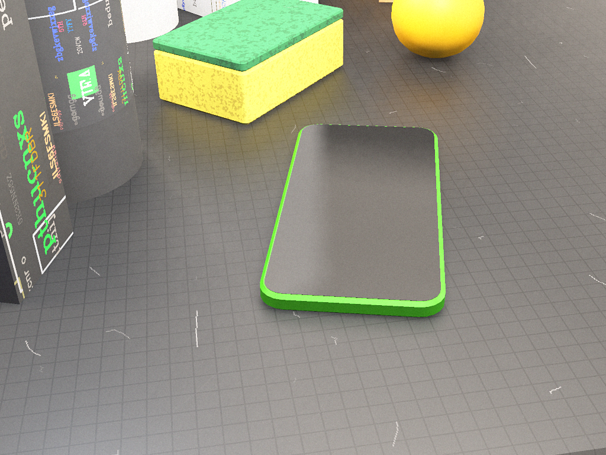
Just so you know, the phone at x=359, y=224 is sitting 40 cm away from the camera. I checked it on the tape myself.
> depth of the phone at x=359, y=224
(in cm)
40 cm
